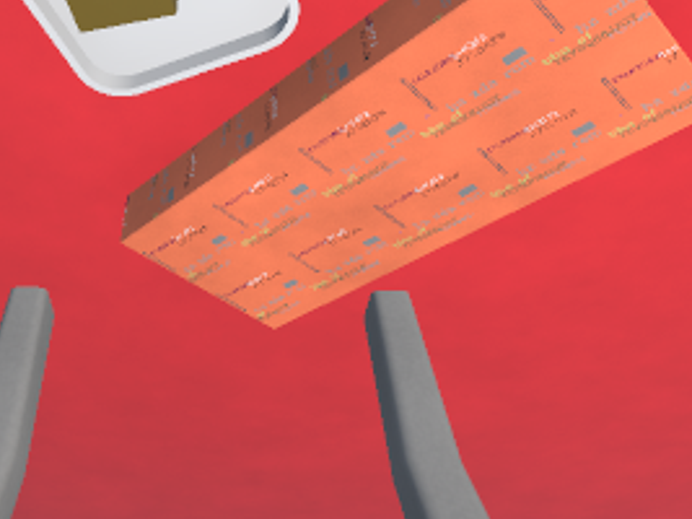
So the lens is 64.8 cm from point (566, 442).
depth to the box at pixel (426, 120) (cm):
29.1
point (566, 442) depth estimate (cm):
64.8
